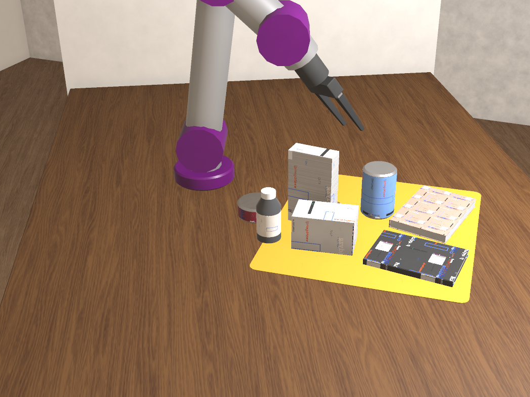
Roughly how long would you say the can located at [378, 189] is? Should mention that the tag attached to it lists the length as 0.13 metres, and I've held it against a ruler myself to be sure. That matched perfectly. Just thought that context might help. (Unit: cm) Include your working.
Physical size = 13.0 cm (as stated)
There's nothing to calculate: the length is 13.0 cm.
